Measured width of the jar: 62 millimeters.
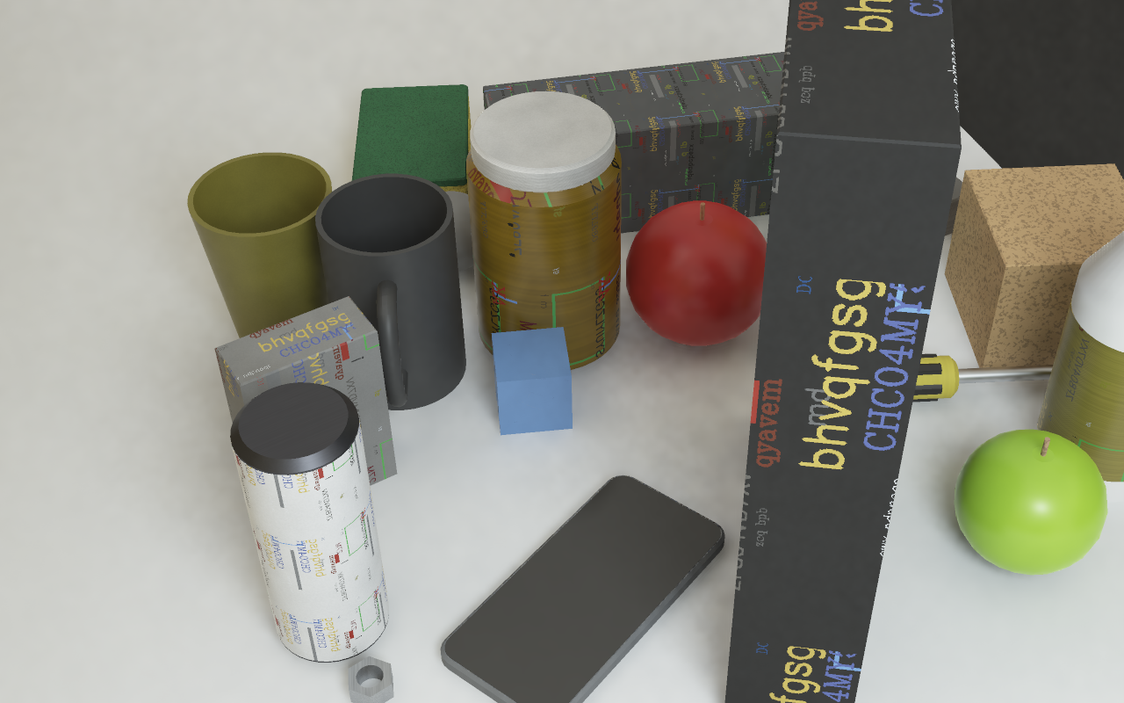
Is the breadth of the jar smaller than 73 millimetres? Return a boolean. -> True
